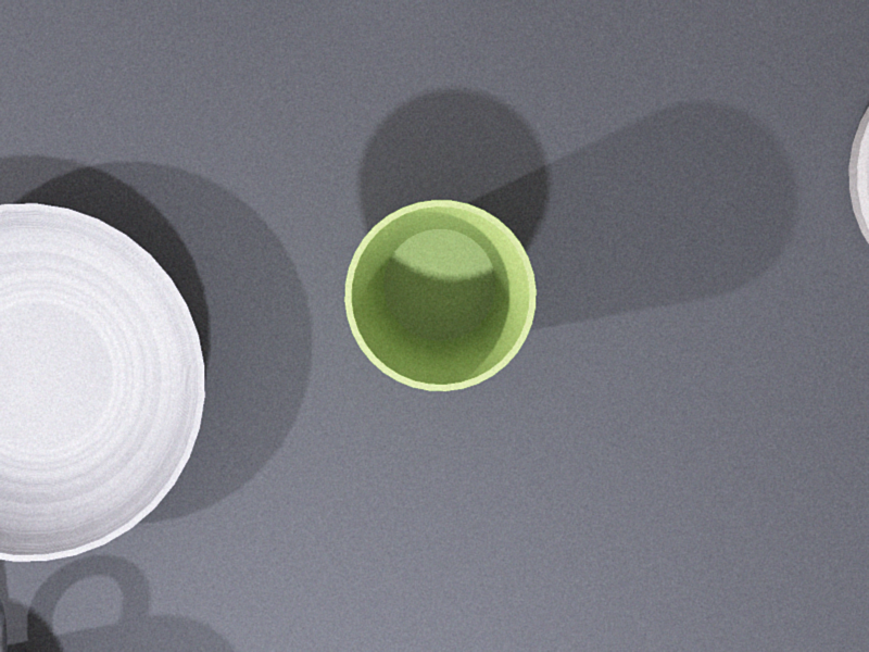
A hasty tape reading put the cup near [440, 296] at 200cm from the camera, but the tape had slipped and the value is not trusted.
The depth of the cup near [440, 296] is 139cm.
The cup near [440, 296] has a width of 9cm.
